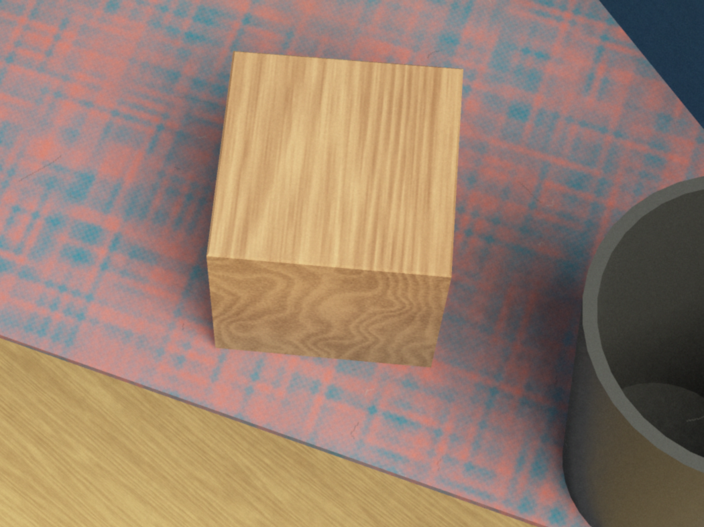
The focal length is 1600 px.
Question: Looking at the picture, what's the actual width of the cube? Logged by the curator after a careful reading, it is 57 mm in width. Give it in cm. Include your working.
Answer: Actual size = 5.7 cm (your figure)
No estimate is needed, so the answer is 5.7 cm.
